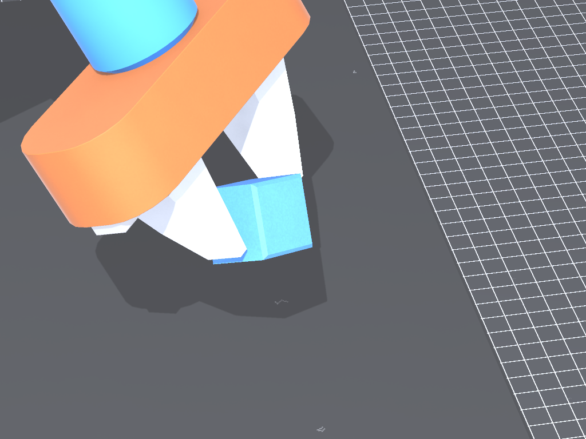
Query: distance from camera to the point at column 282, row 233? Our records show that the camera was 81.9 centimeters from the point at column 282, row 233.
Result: 81.9 centimeters
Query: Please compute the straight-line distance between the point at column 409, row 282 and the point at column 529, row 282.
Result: 125.9 centimeters
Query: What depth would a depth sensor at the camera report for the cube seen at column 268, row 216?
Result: 81.3 centimeters
